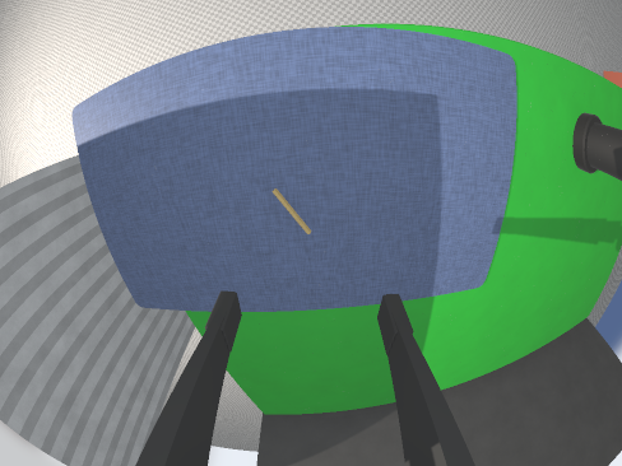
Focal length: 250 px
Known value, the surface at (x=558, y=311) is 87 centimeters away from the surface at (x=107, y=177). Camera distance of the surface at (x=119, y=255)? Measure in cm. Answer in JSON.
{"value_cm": 26.2}
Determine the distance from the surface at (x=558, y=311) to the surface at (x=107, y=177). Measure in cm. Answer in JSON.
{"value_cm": 87}
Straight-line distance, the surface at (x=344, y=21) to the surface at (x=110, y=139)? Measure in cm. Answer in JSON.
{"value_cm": 90.4}
